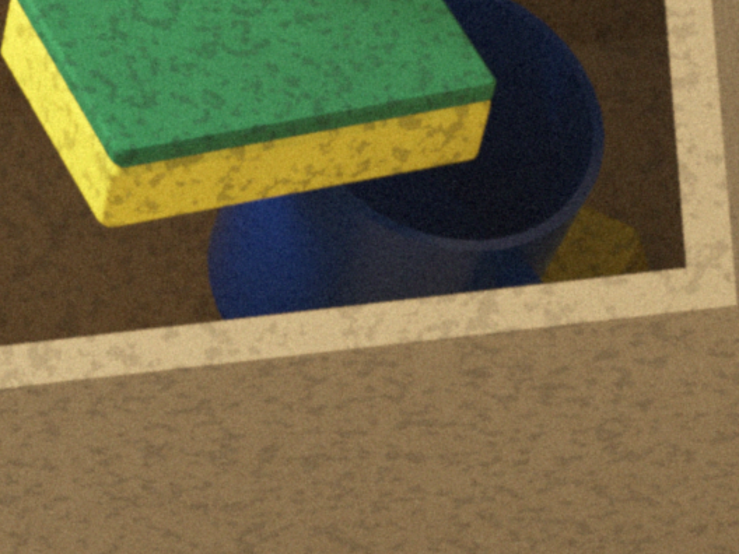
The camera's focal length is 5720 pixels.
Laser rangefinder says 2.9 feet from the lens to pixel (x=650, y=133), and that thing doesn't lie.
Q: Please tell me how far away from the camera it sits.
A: It's 2.9 feet, as stated.
